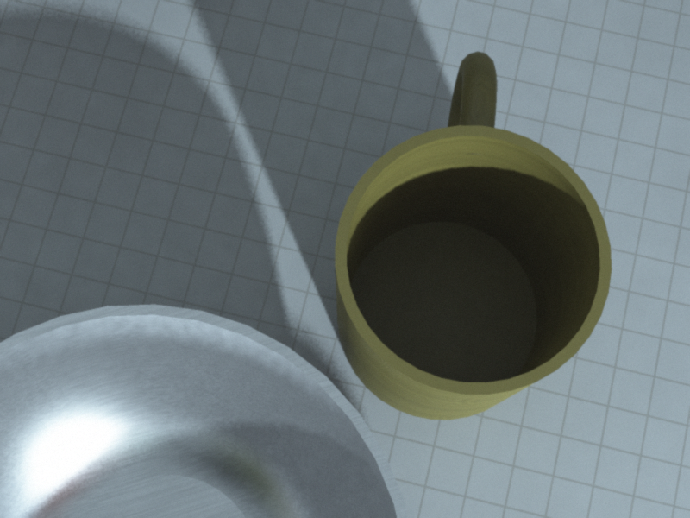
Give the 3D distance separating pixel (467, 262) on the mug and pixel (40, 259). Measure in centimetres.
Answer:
15 centimeters
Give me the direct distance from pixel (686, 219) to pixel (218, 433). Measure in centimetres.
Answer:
18 centimeters
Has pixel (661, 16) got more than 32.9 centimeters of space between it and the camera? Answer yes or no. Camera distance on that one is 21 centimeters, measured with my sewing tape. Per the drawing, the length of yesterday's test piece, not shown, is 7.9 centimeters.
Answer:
no
